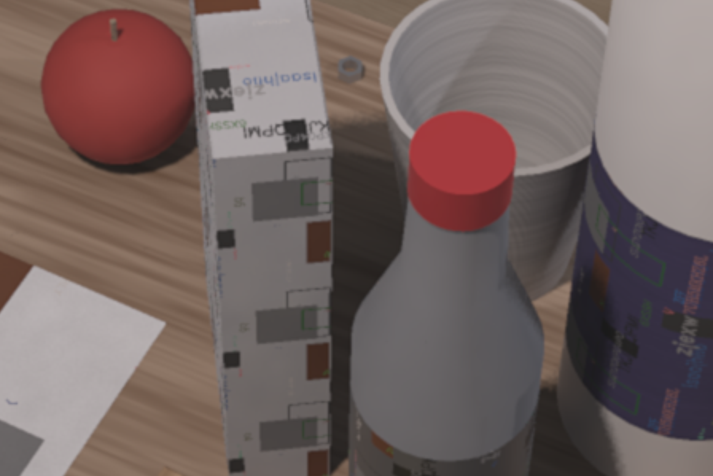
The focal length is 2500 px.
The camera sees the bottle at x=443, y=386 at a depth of 0.751 m.
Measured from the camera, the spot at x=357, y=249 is 0.968 m away.
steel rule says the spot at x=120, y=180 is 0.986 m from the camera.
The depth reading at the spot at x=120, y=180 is 0.986 m.
